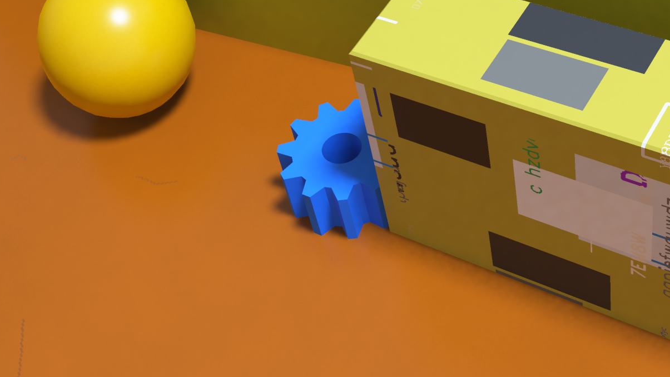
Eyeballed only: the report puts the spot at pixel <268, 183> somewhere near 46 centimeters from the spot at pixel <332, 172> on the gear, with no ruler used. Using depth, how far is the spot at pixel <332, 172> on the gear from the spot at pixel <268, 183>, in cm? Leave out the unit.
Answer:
4
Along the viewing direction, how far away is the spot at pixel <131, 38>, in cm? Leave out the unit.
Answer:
43
